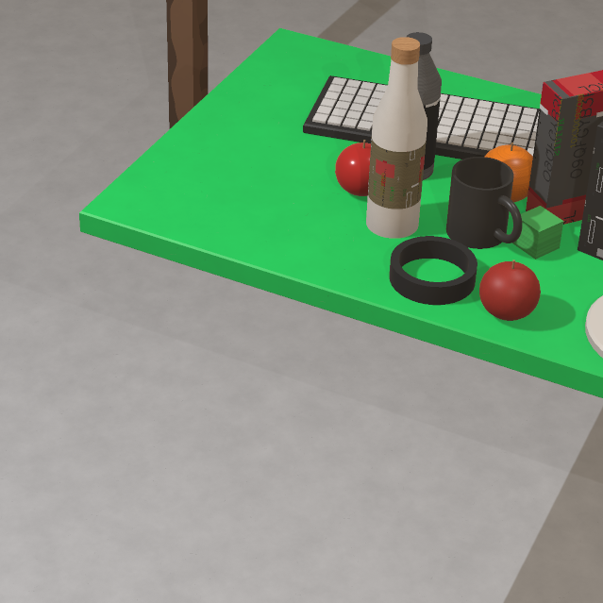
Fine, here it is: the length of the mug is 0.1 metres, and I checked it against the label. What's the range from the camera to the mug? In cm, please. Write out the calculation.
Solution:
Real size ≈ 10.0 cm (given)
Endpoints: (484, 157), (484, 248)
Size in pixels = 248 − 157 = 91 px
Focal length ≈ 1580 px
Depth = focal length × real size / size in pixels = 1580 × 10.0 / 91 = 173.6 cm
